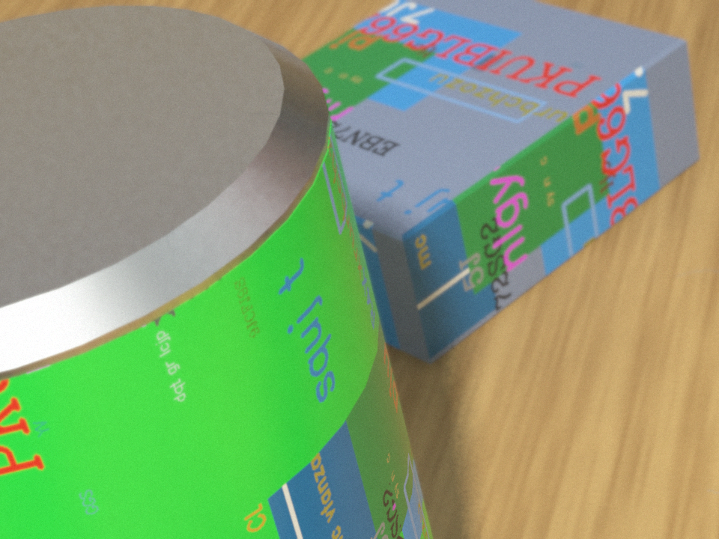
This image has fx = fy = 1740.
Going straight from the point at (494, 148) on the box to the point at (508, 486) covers 6.8 centimetres.
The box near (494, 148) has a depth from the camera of 32.6 centimetres.
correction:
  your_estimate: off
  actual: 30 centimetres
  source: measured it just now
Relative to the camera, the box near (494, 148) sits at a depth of 30 centimetres.
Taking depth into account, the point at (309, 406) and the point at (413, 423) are 12 centimetres apart.
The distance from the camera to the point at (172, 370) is 15.4 centimetres.
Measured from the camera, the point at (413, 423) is 28.6 centimetres away.
